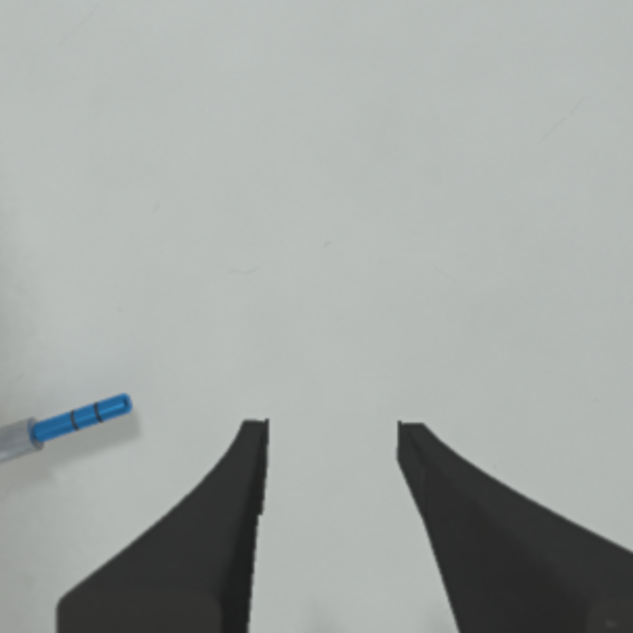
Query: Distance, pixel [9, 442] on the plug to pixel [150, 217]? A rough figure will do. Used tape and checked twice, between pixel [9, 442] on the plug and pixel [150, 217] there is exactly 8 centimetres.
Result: 8 centimetres
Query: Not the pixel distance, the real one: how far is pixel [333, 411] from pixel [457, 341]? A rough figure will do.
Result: 4 centimetres
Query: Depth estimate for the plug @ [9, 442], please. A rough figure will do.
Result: 20 centimetres
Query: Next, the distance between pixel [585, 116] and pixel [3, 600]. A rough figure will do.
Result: 24 centimetres
